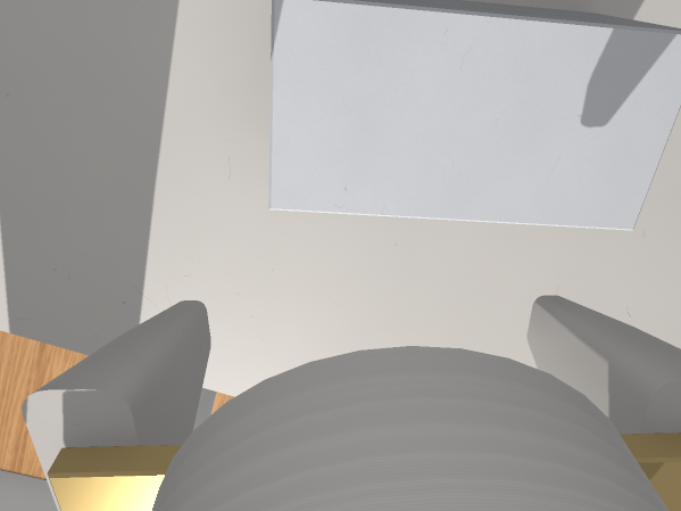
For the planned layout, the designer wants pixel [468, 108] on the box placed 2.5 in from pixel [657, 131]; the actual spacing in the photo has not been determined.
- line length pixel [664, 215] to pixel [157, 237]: 8.9 in.
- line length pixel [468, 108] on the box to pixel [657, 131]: 2.2 in.
